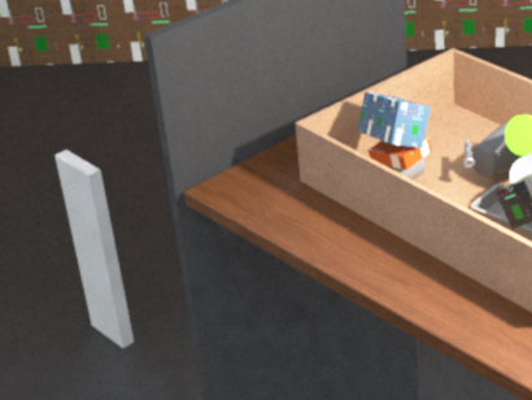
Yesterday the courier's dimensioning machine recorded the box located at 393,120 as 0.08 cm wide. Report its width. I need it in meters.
0.08 cm can't be right. It looks like about 0.08 metres.

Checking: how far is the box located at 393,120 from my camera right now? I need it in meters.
1.96 metres

